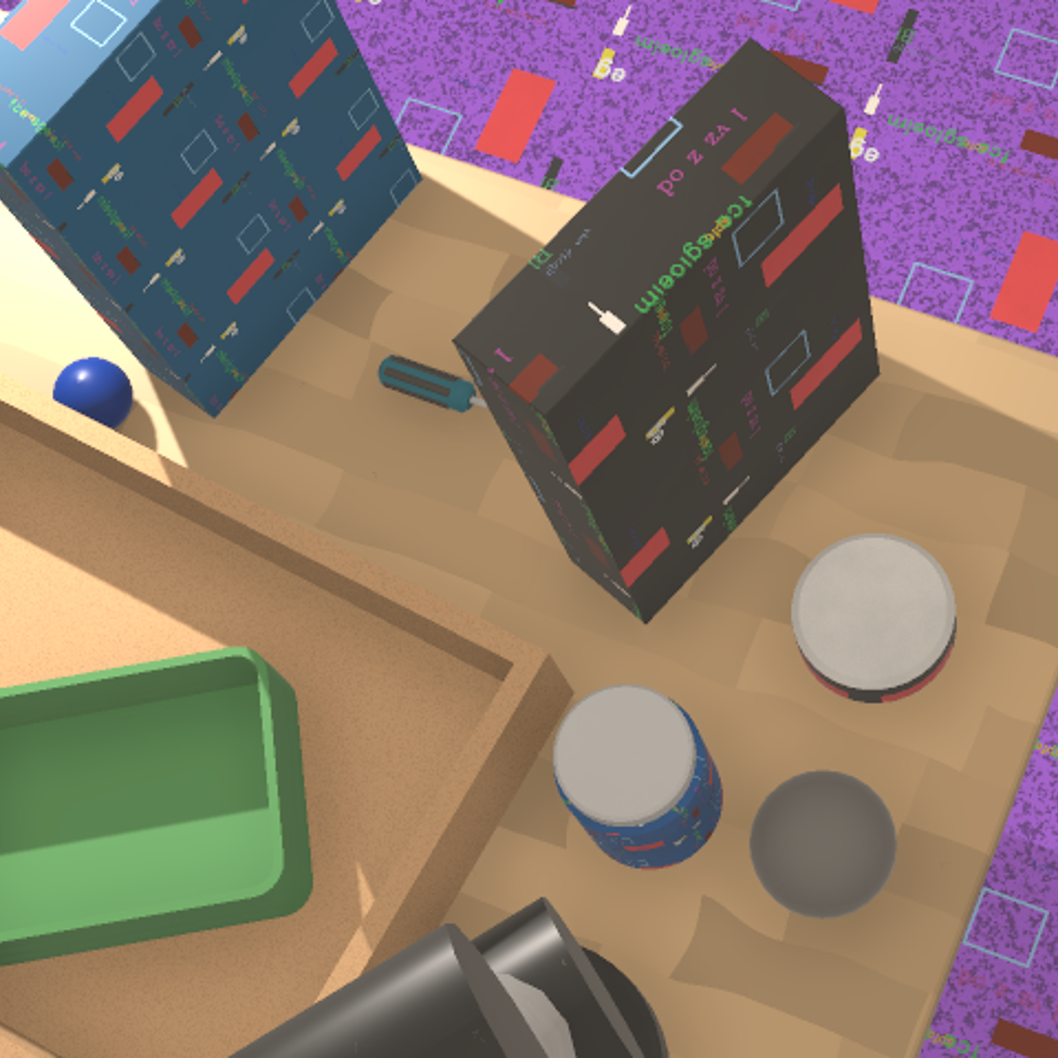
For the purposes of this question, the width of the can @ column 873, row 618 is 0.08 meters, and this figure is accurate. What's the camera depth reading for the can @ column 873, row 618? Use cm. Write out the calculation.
Actual span ≈ 8.0 cm (from the question)
Edge pixels: (792, 618), (955, 618)
Span in pixels = 955 − 792 = 163 px
Focal length ≈ 2400 px
Distance = focal length × actual span / span in pixels = 2400 × 8.0 / 163 = 117.8 cm
